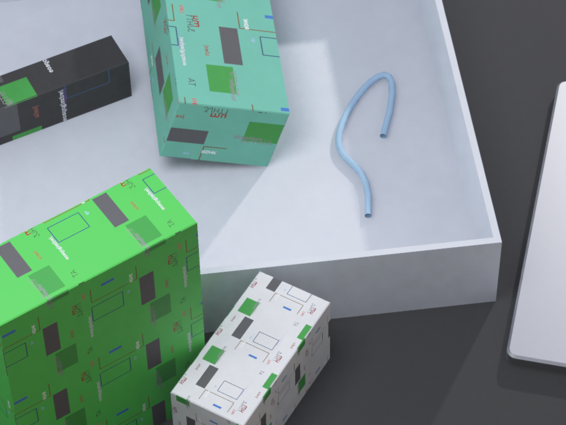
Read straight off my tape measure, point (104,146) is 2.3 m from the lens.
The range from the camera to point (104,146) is 2.3 m.
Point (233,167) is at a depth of 2.3 m.
